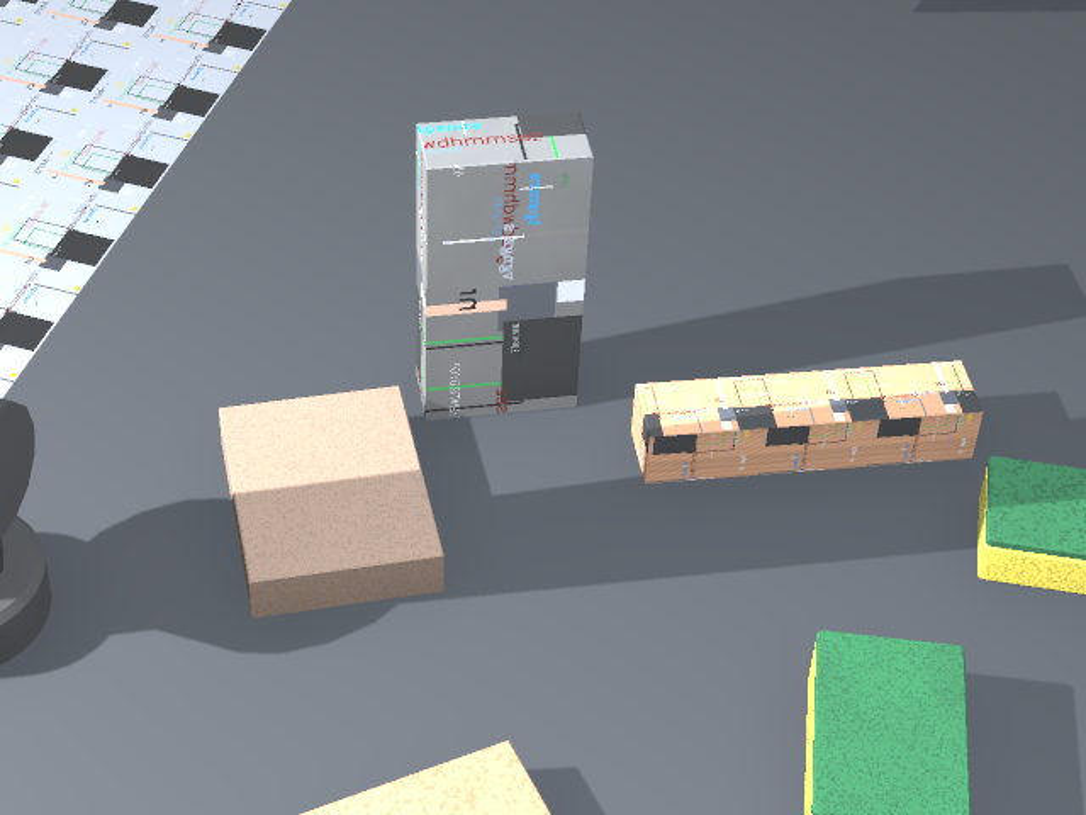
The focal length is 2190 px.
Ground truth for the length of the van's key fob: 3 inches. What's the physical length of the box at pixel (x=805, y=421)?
7.4 inches

